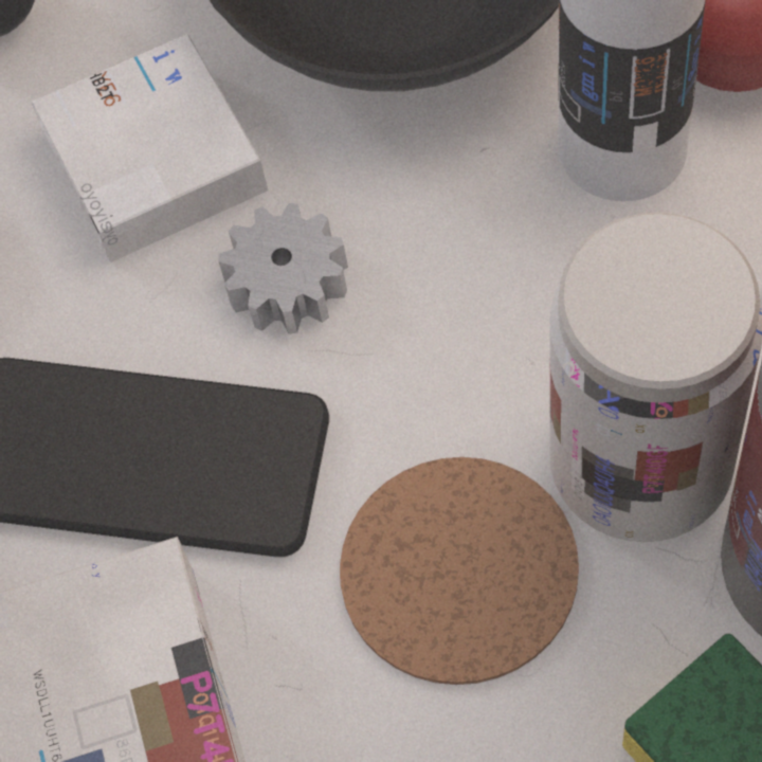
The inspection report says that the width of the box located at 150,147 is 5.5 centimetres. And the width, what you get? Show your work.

Physical span = 5.5 cm, as given
Answer: 5.5 cm
